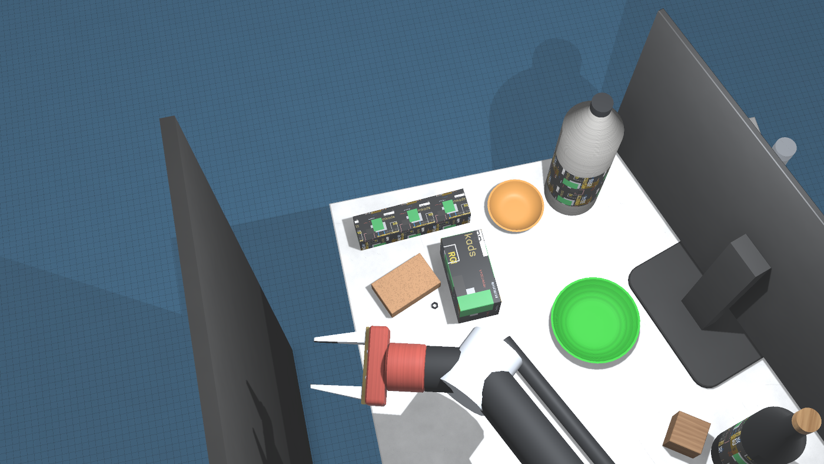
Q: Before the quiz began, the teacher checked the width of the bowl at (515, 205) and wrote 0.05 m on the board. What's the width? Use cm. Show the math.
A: Physical size = 5.0 cm (your figure)
So the width is 5.0 cm.
